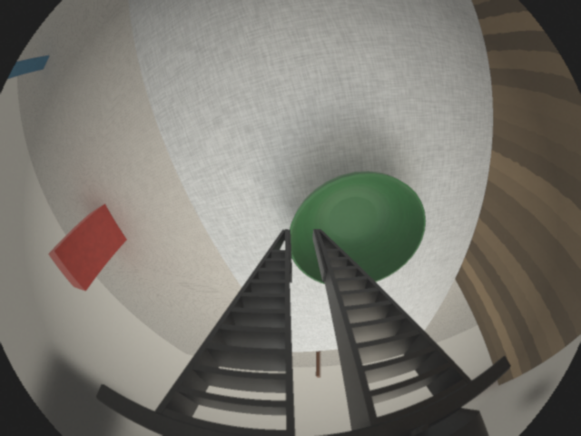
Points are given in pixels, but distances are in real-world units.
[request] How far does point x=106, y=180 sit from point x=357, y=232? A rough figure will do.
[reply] 209 centimetres.
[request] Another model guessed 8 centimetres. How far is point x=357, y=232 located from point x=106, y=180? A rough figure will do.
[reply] 209 centimetres.
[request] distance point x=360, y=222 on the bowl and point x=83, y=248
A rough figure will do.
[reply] 218 centimetres.
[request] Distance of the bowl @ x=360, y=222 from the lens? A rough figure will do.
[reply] 28 centimetres.
